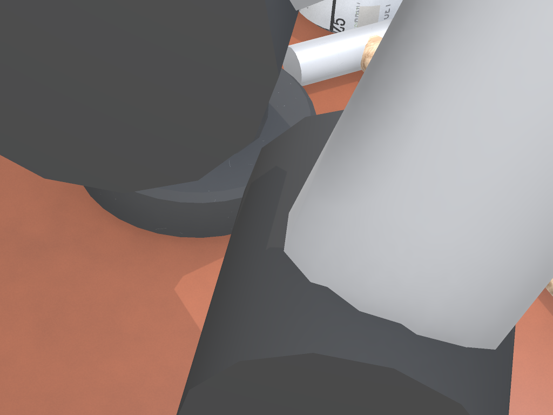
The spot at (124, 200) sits 72.1 cm from the camera.
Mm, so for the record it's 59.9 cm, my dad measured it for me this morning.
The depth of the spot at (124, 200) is 59.9 cm.
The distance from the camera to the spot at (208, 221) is 59.7 cm.
